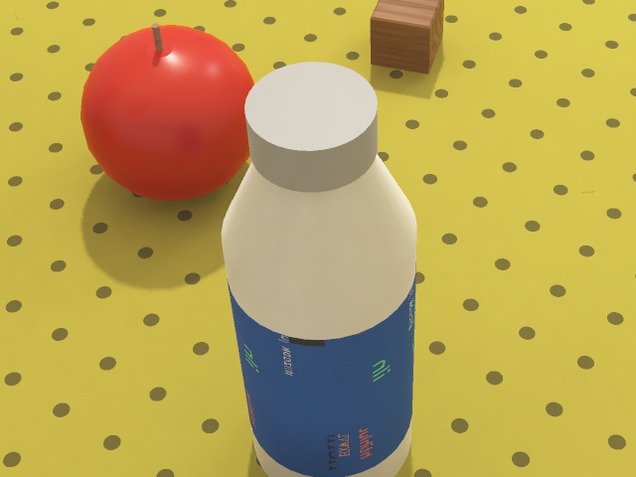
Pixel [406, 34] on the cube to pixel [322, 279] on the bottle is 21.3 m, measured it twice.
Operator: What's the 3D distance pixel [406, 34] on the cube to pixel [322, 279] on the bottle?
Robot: I think there's been a mix-up: it looks like 21.3 cm, not 21.3 m.
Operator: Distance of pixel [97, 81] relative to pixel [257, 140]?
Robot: 16.1 cm or so.
